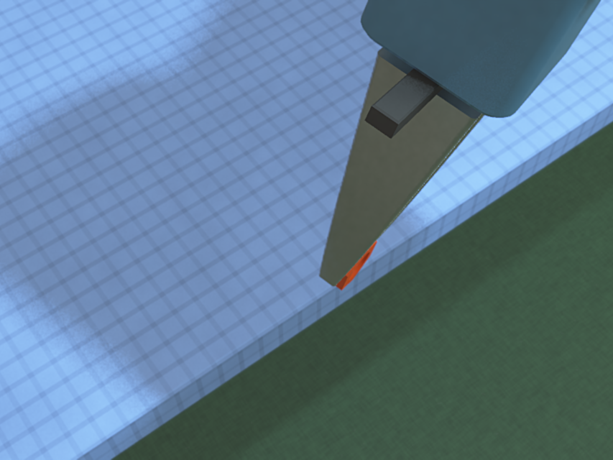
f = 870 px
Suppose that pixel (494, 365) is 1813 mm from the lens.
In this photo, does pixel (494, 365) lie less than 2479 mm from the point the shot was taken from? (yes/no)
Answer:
Yes.
